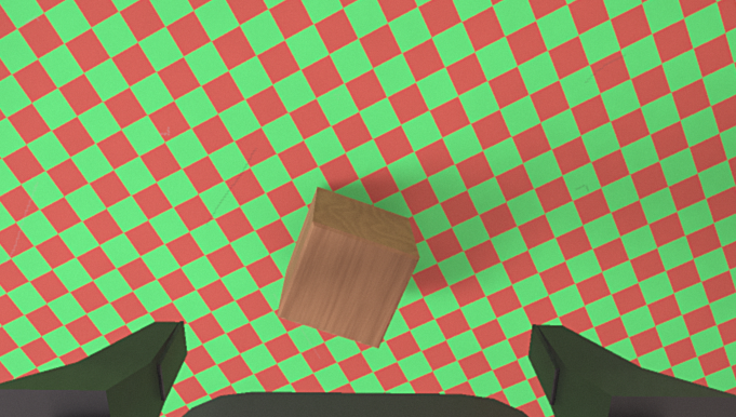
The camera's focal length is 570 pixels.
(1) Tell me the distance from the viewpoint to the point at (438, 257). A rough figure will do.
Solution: Along the camera's viewing axis, the point at (438, 257) is 21 cm out.
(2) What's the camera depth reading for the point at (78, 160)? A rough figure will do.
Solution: The camera is separated from the point at (78, 160) by 19 cm.
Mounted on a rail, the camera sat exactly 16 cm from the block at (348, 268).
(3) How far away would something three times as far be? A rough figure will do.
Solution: That comes to 48 cm.
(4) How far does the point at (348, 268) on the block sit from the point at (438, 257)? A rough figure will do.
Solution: The vector from the point at (348, 268) on the block to the point at (438, 257) has a length of 5 cm.
